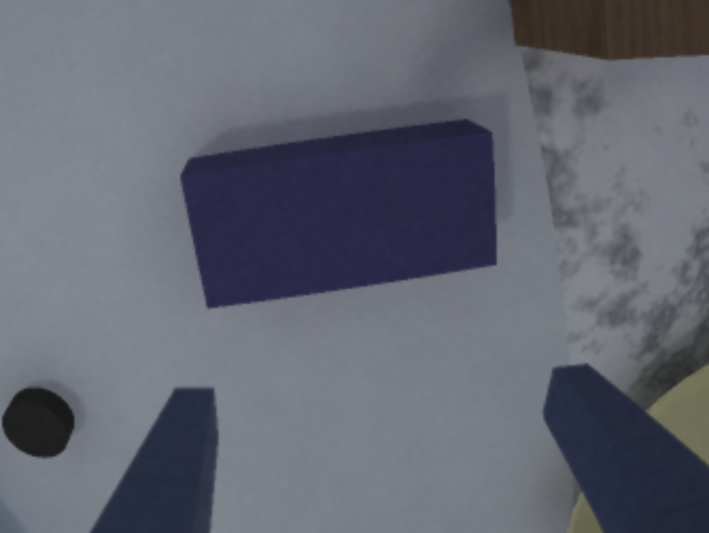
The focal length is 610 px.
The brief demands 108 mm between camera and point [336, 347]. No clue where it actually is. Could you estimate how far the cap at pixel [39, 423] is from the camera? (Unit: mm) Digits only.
208

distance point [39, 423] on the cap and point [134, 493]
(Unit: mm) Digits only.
170

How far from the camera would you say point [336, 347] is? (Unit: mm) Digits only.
223

